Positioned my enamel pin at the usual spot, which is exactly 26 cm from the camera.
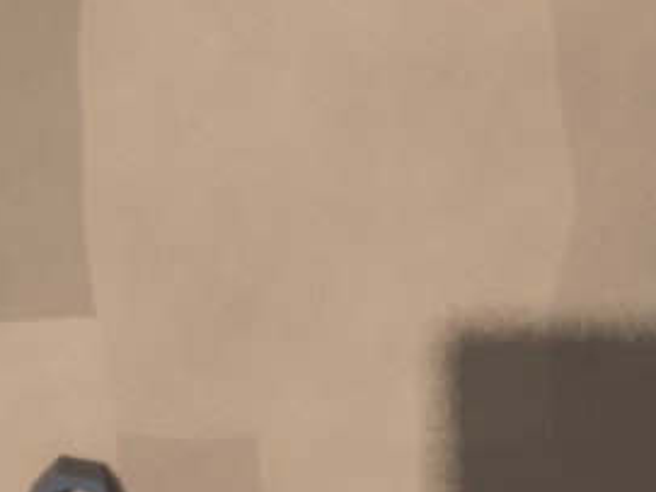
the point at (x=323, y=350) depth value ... 18.2 cm.
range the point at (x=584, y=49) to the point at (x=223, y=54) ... 5.4 cm.
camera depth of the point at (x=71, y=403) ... 18 cm.
